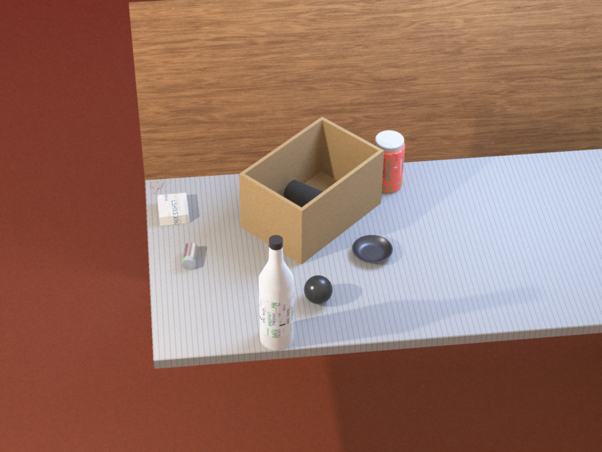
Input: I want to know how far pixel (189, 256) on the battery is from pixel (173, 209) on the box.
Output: 0.18 meters
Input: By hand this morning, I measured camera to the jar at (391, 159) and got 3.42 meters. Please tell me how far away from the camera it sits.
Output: 3.42 meters
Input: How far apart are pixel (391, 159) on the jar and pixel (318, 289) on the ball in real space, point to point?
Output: 0.44 meters
